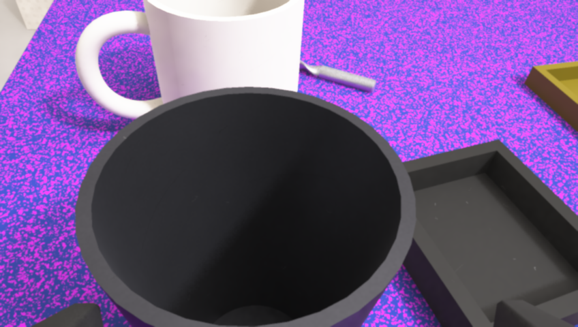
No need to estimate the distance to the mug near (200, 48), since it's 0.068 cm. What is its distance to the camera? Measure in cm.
I think there's been a mix-up: it looks like 18.6 cm, not 0.068 cm.
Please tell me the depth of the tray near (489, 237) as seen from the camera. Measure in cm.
21 cm
